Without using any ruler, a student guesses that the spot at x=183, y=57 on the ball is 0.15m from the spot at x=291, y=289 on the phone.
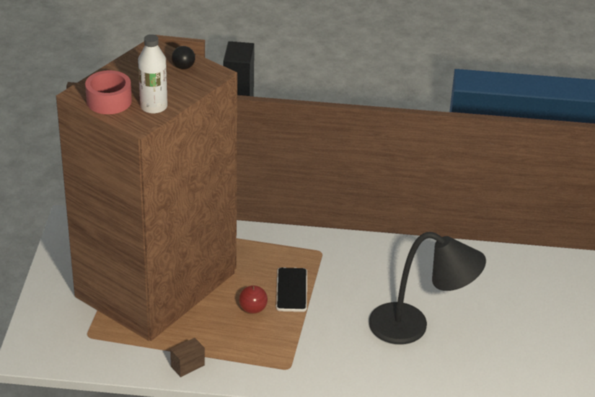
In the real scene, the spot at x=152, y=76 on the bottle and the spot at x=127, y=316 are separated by 0.65m, point to point.
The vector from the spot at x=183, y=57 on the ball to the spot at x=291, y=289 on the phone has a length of 0.68m.
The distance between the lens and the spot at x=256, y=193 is 4.06m.
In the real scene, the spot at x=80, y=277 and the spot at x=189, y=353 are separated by 0.36m, point to point.
